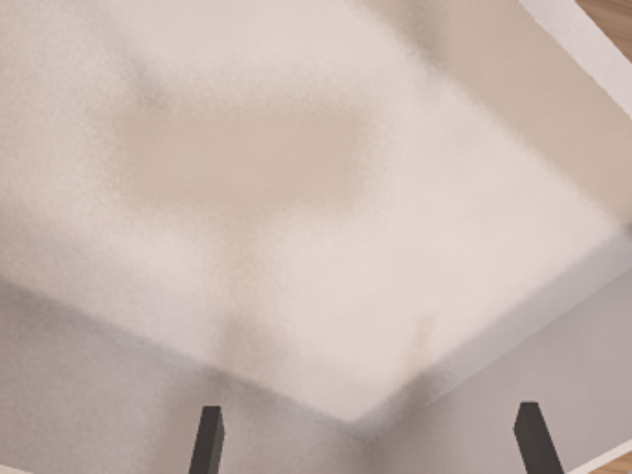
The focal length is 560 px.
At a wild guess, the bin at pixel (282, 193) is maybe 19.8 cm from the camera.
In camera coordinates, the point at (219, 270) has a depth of 19.9 cm.
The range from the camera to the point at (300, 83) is 15.3 cm.
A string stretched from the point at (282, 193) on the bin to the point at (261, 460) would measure 11.5 cm.
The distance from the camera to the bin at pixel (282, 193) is 17.8 cm.
